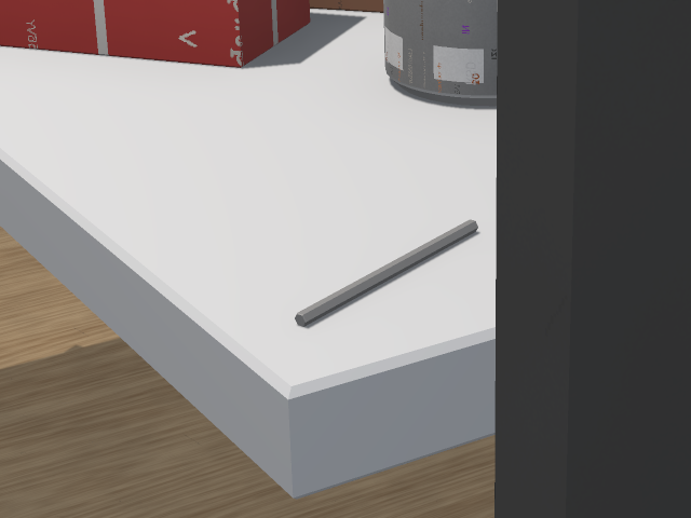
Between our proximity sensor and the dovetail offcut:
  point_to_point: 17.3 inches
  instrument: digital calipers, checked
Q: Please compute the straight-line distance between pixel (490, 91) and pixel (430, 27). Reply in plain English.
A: About 1.2 inches apart.
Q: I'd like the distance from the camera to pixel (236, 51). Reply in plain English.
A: 24.2 inches.
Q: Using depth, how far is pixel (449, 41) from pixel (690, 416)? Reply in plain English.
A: About 11.7 inches, straight-line.
